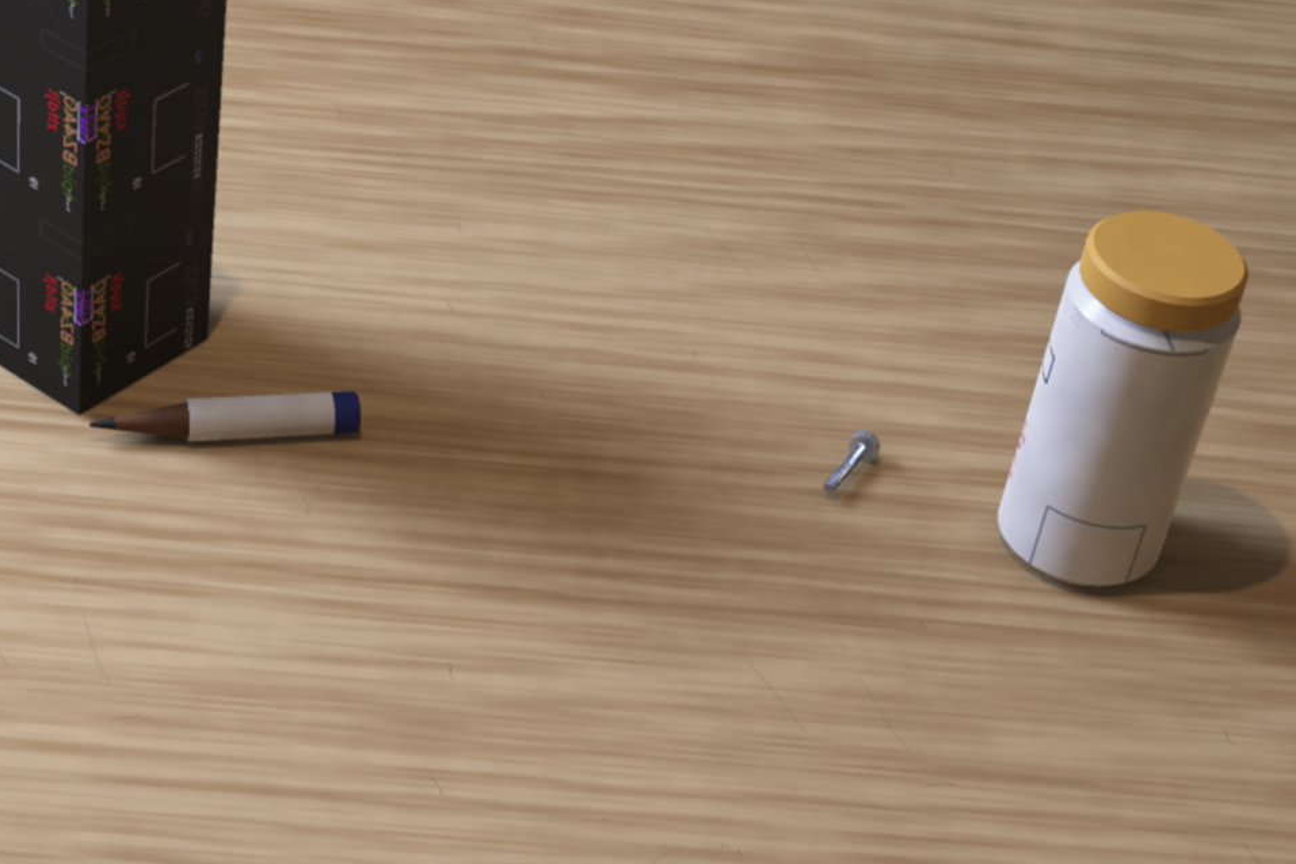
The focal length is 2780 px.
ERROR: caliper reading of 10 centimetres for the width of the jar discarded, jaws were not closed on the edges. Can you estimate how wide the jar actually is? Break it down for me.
Distance from the camera ≈ 102.2 cm
Edge pixels: (1039, 371), (1203, 425)
Size in pixels = √((1203 - 1039)² + (425 - 371)²) = 173 px
True size = distance from the camera × size in pixels / focal length = 102.2 × 173 / 2780 = 6.4 cm
